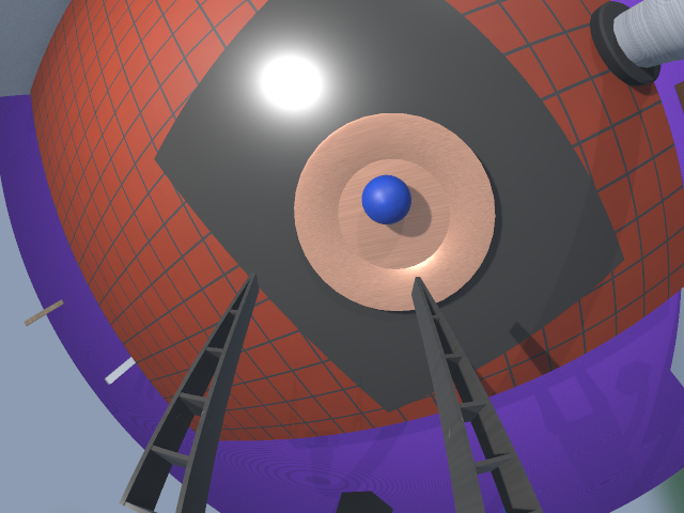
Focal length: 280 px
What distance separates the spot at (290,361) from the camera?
340 mm
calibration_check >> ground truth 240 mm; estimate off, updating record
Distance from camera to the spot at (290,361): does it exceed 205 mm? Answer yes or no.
yes
